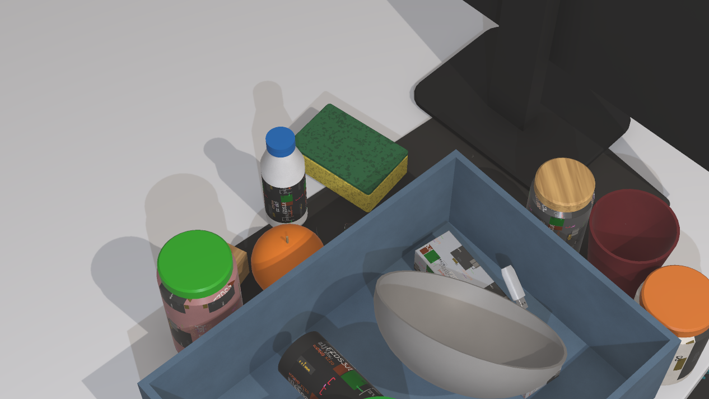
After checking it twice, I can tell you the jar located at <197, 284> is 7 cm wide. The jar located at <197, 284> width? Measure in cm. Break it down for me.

Real span ≈ 7.0 cm (from the question)
Answer: 7.0 cm
